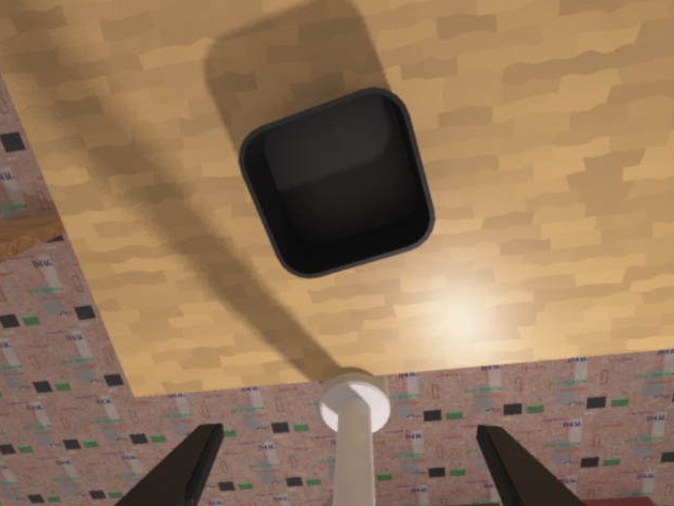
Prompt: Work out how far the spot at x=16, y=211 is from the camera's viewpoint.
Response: Approx. 51 inches

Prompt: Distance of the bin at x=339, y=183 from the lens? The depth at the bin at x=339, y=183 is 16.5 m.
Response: Roughly 16.5 inches. The 16.5 m figure must have the wrong number or unit.

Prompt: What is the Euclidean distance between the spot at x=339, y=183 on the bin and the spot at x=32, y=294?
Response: Approx. 58.3 inches

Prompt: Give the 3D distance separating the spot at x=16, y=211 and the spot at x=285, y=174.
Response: Approx. 52 inches

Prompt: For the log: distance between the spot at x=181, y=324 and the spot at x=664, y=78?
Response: Approx. 22.6 inches

